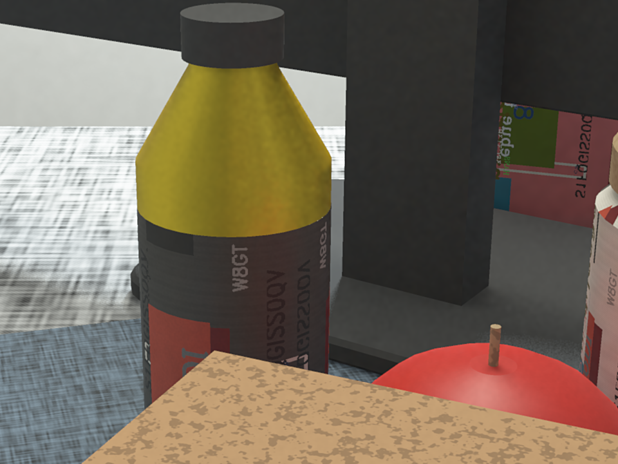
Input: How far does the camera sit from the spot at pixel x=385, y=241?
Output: 51.7 cm
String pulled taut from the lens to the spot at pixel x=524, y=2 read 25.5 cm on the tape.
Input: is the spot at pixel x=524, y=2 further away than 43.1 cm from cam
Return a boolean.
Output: false
